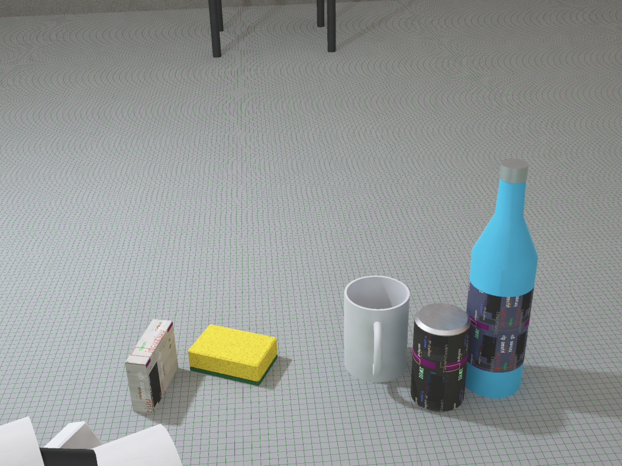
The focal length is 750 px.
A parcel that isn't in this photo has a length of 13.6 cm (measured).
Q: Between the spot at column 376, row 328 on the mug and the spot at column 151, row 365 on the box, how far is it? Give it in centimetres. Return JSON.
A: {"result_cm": 27.8}
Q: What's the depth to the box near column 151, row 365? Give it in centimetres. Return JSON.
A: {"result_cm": 91.2}
